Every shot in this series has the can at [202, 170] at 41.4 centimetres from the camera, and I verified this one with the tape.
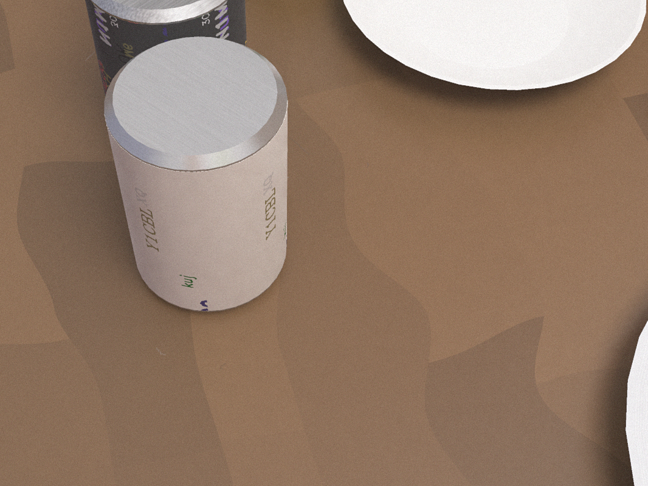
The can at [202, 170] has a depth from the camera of 41.4 centimetres.
